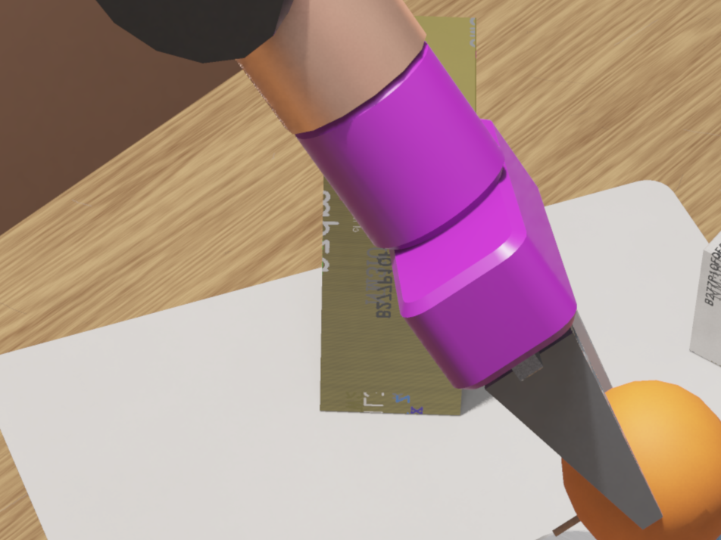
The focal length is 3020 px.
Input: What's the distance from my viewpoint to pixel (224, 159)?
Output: 1541 millimeters
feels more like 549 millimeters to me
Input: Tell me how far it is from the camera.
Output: 1541 millimeters
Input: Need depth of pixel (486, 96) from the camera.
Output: 1579 millimeters
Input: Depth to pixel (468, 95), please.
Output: 1332 millimeters
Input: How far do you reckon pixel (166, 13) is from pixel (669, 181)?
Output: 669 millimeters
